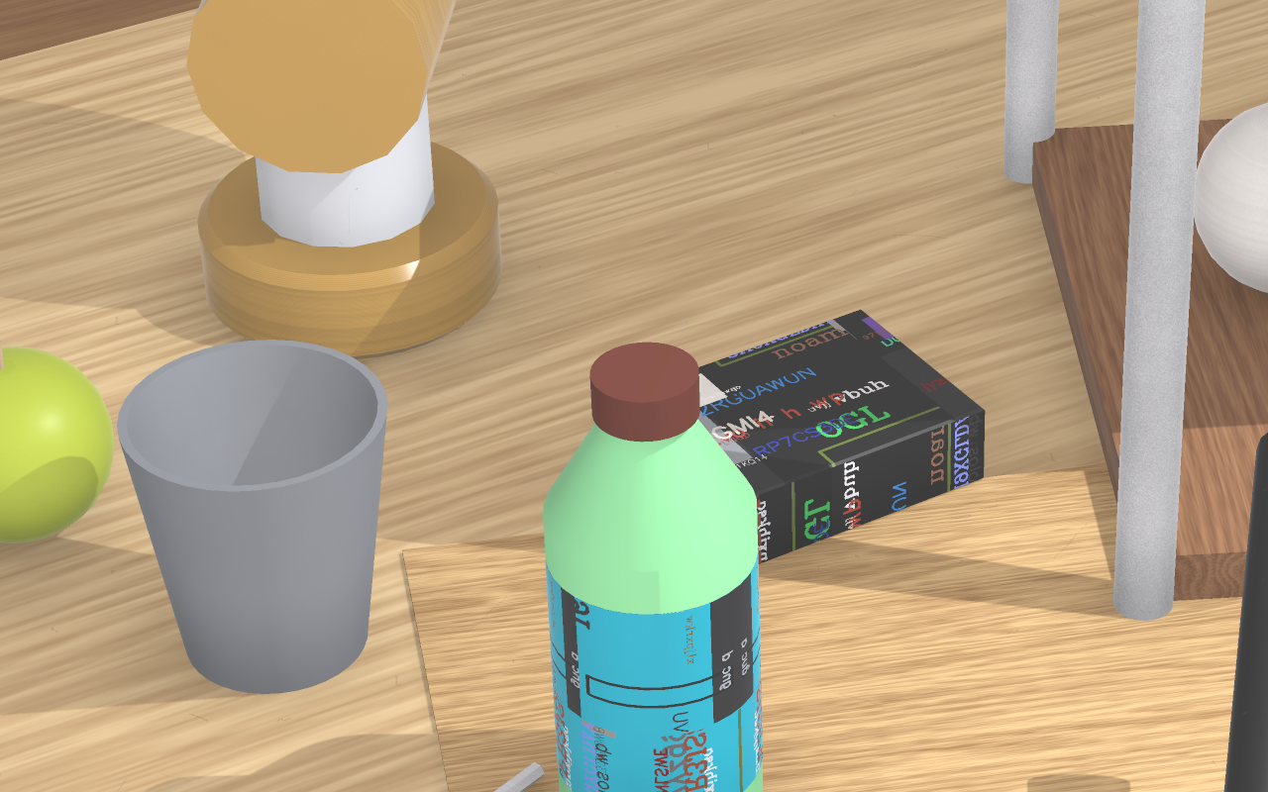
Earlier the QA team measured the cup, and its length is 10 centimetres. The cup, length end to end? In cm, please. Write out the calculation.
Actual size = 10.0 cm (from the question)
No estimate is needed, so the answer is 10.0 cm.
